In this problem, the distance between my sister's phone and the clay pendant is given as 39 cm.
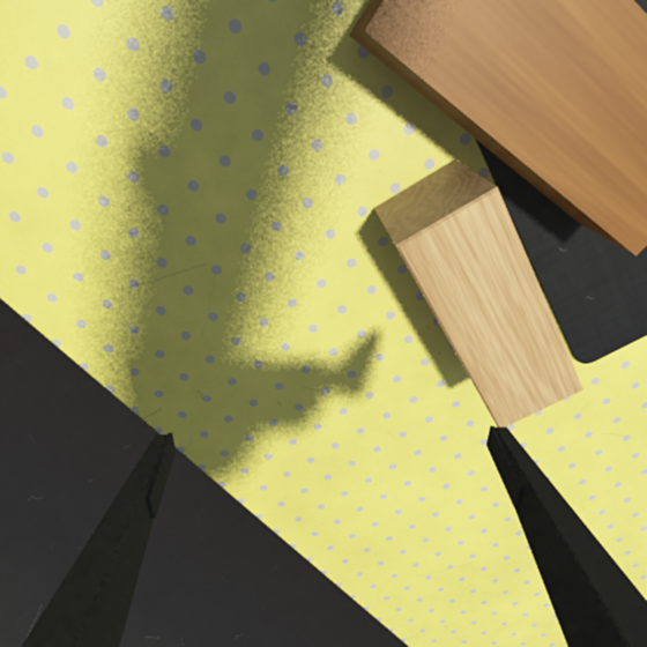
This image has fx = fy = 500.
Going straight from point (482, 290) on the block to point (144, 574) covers 34.2 cm.
